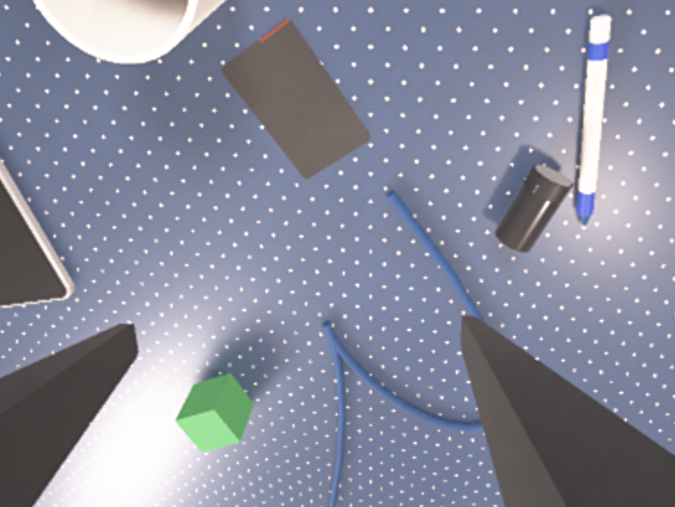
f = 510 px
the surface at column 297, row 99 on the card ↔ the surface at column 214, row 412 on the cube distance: 25 centimetres.
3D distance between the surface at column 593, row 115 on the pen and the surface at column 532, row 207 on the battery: 6 centimetres.
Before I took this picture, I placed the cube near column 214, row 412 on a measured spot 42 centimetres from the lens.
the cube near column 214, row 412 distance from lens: 42 centimetres.
